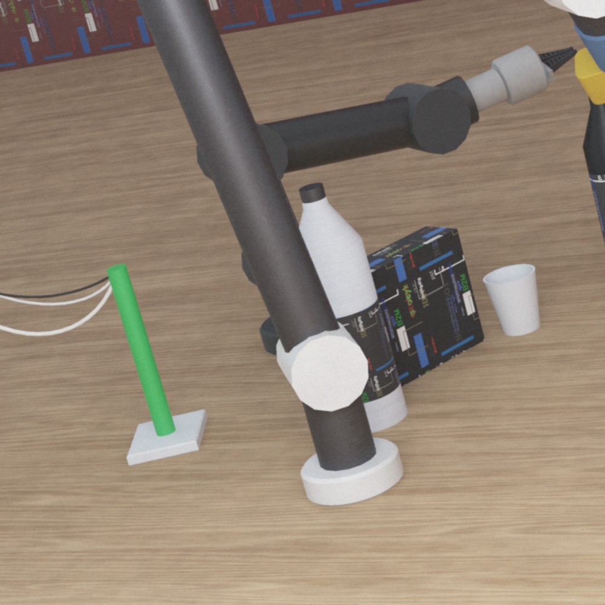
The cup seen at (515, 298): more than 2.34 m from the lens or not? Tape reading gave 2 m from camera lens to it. No
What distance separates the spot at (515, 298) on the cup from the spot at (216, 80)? About 0.5 m
